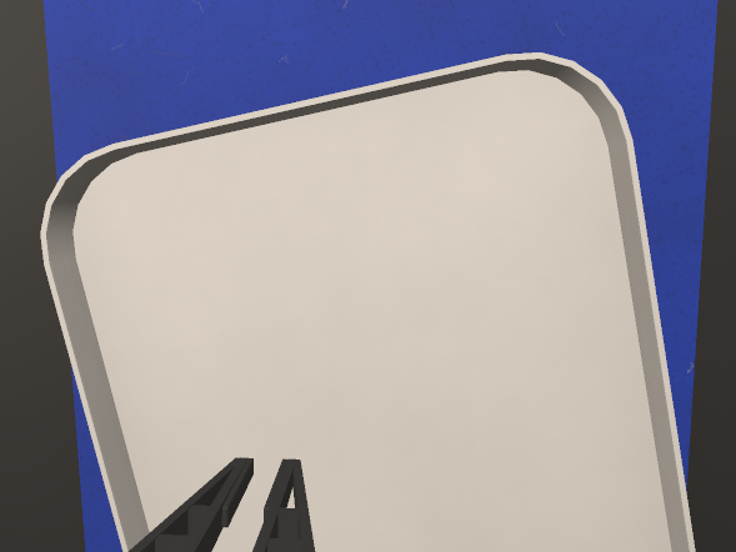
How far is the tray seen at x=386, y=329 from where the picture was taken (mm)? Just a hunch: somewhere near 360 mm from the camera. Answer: It's roughly 247 mm from the lens.
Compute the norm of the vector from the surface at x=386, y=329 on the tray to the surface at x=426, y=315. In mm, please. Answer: It comes to 17 mm.
